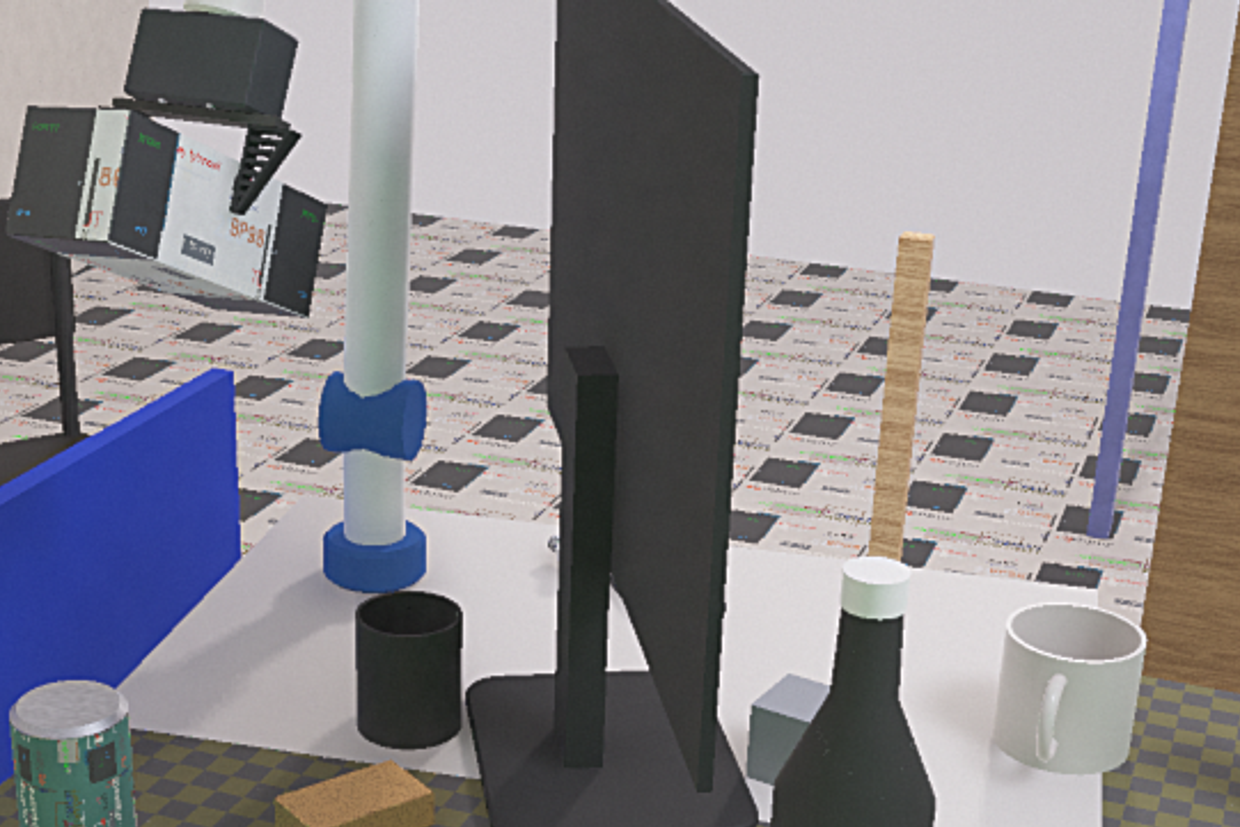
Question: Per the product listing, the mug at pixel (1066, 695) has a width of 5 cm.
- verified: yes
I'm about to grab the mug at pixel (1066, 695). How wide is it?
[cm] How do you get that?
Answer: Physical span = 5.0 cm (given)
So the width is 5.0 cm.
